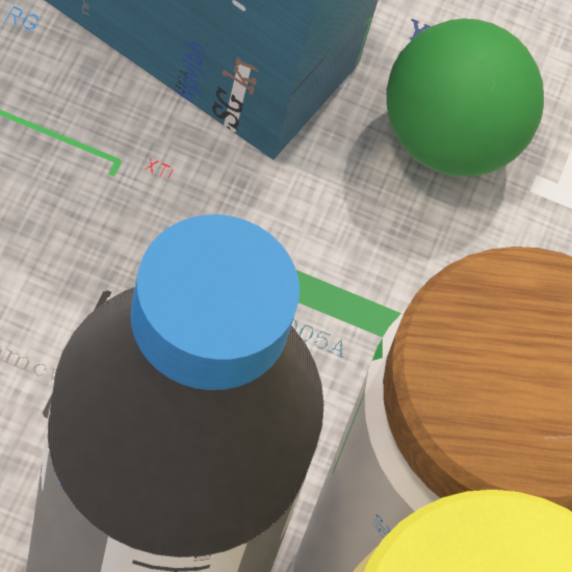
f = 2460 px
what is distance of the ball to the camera 636mm
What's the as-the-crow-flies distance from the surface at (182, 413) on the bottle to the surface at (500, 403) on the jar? 65mm
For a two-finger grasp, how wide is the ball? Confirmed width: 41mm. 41mm
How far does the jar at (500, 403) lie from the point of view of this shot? 489mm
